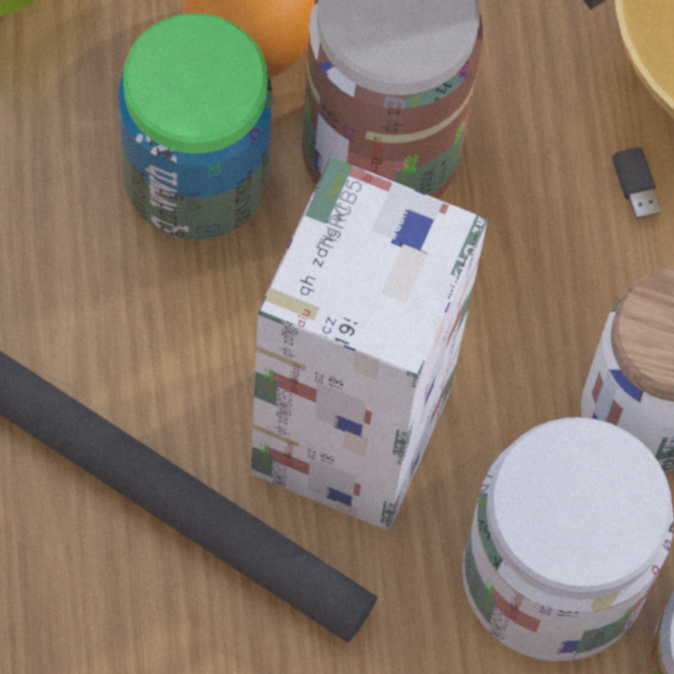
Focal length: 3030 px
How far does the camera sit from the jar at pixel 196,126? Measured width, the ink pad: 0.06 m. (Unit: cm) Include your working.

Real size ~ 6.6 cm
Endpoints: (121, 126), (271, 126)
Size in pixels = 271 - 121 = 150 px
Depth = focal length * real size / size in pixels = 3030 * 6.6 / 150 = 133.3 cm
